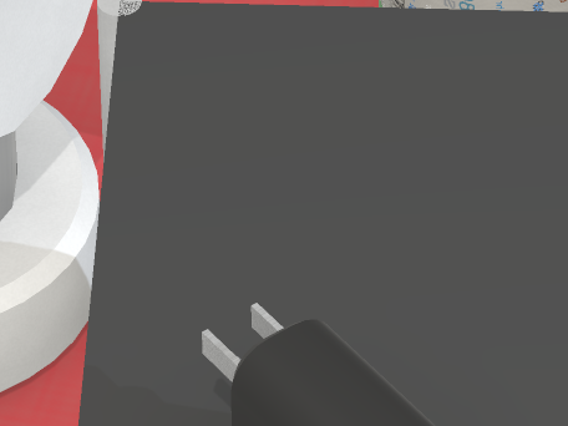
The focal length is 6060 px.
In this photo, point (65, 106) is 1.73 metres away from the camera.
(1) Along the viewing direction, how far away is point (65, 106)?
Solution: Depth: 1.73 metres.
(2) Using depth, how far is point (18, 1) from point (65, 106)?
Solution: 0.16 metres
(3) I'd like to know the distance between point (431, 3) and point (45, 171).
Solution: 0.13 metres
